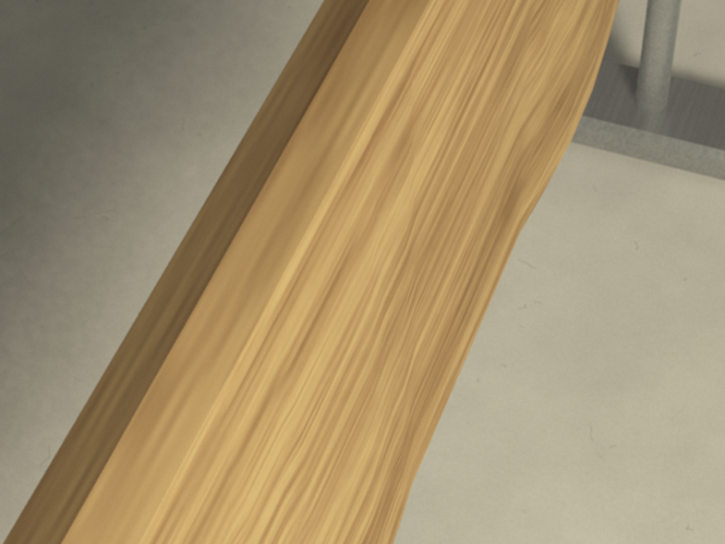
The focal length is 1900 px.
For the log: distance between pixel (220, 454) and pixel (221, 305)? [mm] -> 17
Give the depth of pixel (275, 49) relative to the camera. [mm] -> 607
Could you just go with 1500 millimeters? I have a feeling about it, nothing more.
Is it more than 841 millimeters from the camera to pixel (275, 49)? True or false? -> false
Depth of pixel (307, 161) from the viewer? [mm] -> 239
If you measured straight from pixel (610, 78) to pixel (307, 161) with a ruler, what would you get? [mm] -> 352
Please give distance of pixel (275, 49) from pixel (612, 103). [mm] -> 111
